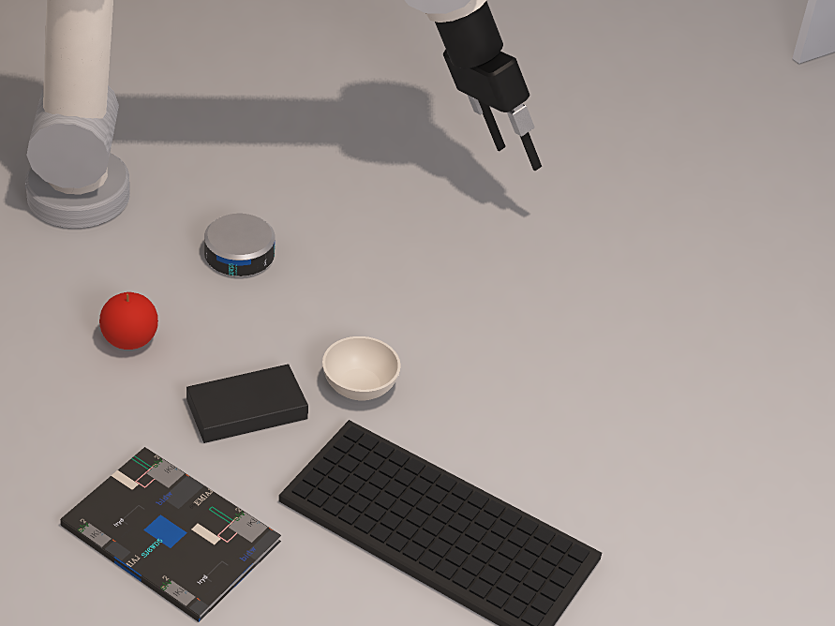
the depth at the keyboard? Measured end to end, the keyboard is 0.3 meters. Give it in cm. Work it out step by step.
True size = 30.0 cm (your figure)
Endpoints: (315, 456), (571, 601)
Apparent size = √((571 − 315)² + (601 − 456)²) = 294 px
Focal length ≈ 1590 px
Depth = focal length × true size ÷ apparent size = 1590 × 30.0 ÷ 294 = 162.2 cm
